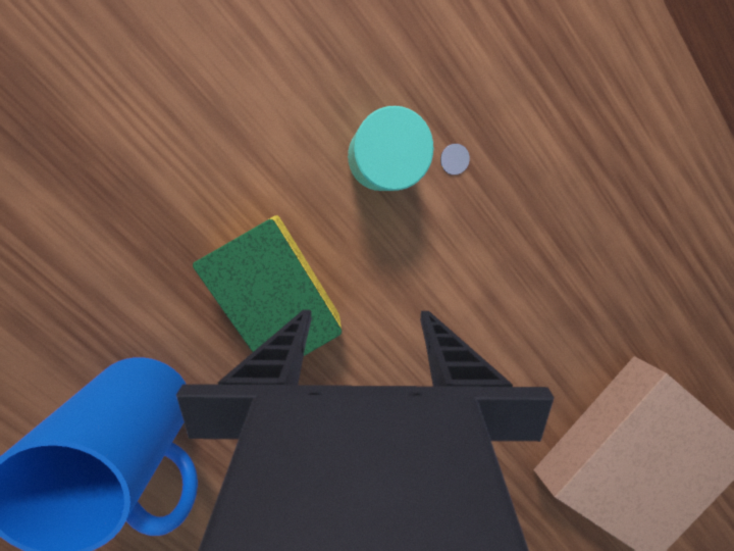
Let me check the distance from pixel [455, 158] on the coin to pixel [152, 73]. roughly 21.9 centimeters
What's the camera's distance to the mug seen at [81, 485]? roughly 25.2 centimeters
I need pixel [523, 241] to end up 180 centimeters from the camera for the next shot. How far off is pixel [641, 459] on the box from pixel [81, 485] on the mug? roughly 43.8 centimeters
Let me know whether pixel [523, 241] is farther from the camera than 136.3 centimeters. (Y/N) N
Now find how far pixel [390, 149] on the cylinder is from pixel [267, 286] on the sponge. roughly 11.9 centimeters
